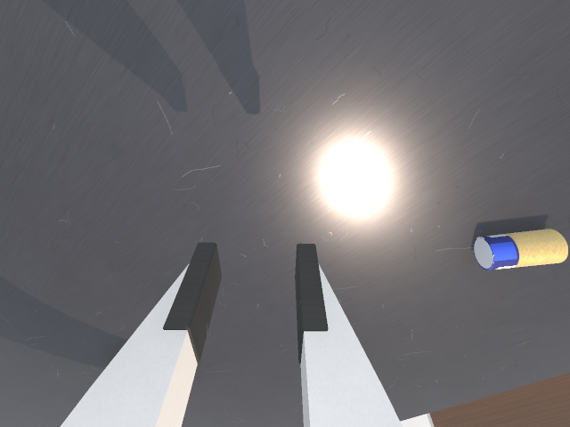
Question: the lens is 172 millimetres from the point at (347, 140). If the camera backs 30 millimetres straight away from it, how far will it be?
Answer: Going by the figure you gave, it's 202 millimetres.

